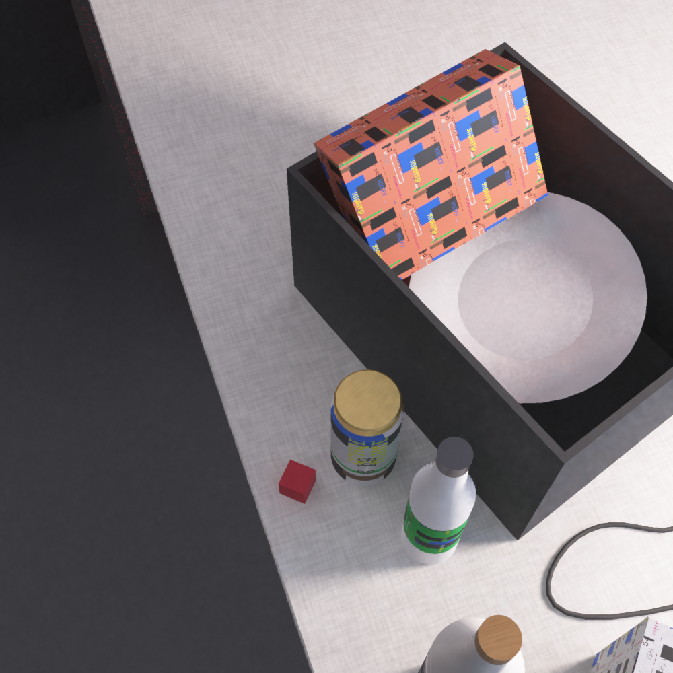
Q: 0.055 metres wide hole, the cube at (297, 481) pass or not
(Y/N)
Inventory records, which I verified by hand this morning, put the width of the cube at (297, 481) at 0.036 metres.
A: Y.
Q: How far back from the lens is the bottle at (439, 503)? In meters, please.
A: 0.858 metres.
